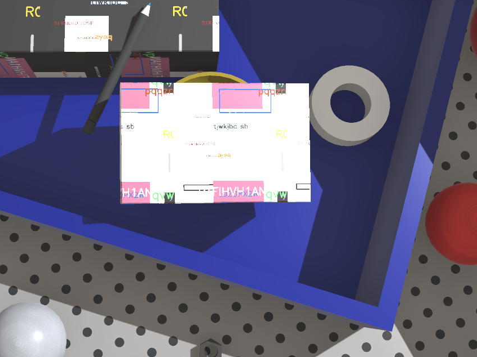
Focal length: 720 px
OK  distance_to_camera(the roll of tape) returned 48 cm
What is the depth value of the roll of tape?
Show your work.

Depth ~ 48.0 cm, as given
There's nothing to calculate: the depth is 48.0 cm.
